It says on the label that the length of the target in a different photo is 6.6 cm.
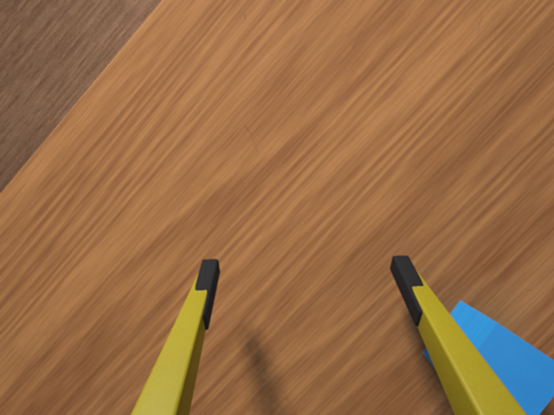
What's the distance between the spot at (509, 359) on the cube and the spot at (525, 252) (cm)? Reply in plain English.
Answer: Straight line: 4.6 centimetres.
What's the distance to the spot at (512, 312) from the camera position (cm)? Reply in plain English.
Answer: 12.9 centimetres, roughly.
